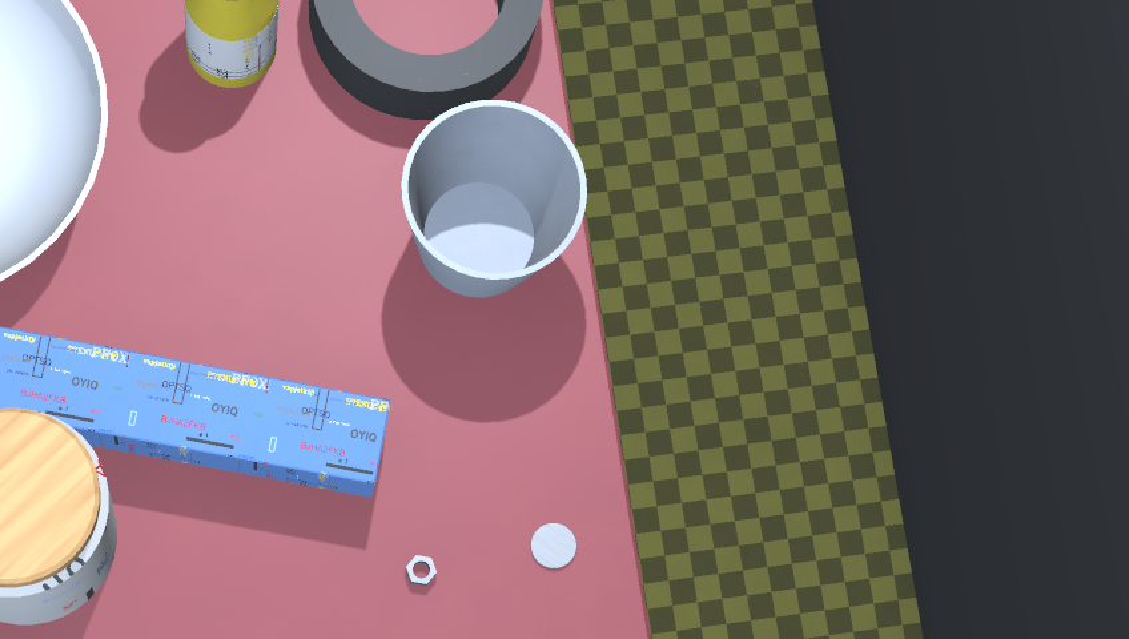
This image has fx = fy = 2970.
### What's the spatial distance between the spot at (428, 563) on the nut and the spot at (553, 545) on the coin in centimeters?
I'd say 6 cm.

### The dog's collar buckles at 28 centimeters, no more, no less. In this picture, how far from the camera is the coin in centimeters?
About 143 cm.

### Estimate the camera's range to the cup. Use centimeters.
About 146 cm from the camera.

